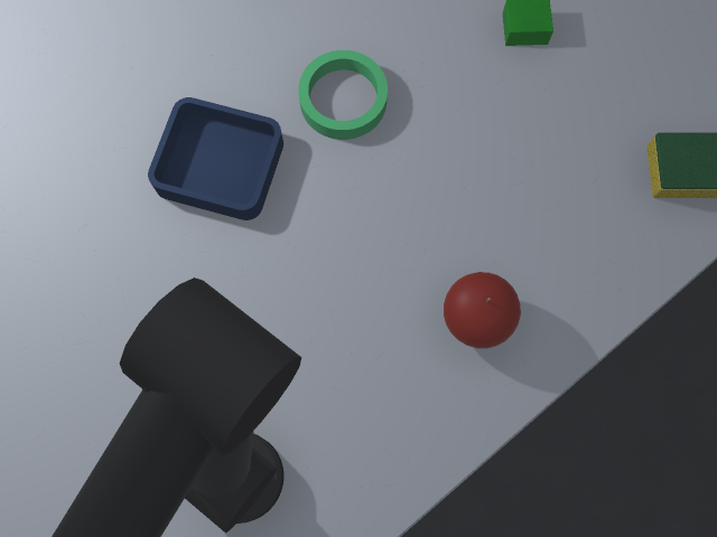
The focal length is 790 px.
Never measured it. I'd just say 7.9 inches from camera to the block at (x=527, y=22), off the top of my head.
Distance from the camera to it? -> 34.9 inches
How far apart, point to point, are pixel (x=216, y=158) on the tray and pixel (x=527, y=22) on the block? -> 14.8 inches
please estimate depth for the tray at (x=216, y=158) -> 34.2 inches
